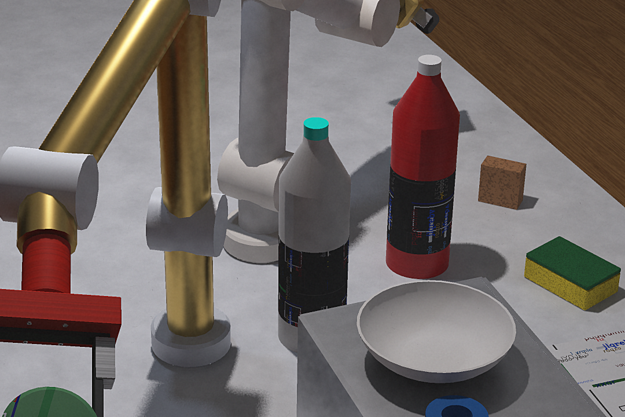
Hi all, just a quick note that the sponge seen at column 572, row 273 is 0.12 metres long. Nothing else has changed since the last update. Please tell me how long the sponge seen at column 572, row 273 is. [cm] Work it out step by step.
Physical span ≈ 12.0 cm (your figure)
There's nothing to calculate: the length is 12.0 cm.
